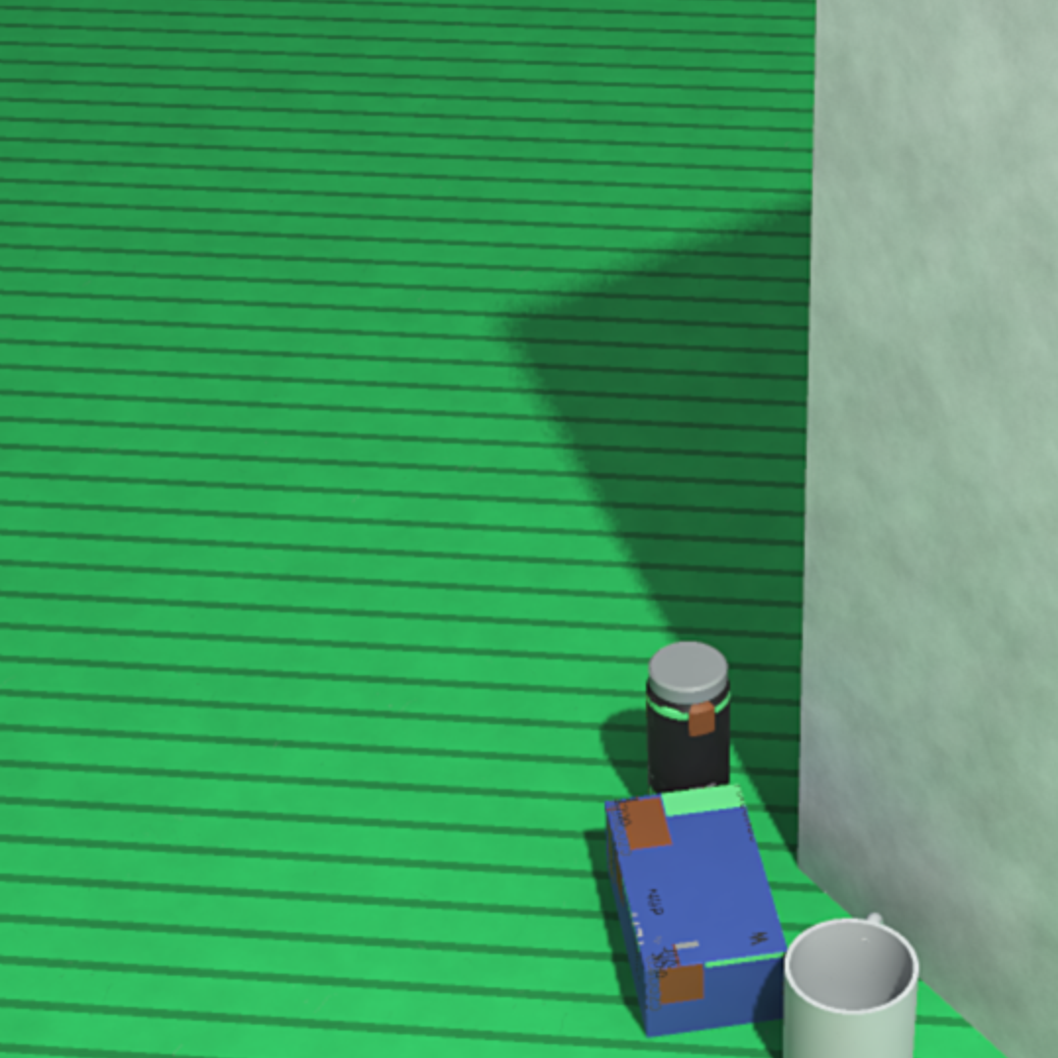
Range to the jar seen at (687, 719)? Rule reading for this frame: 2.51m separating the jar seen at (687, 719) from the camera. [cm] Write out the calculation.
Distance ≈ 251.0 cm (your figure)
There's nothing to calculate: the depth is 251.0 cm.
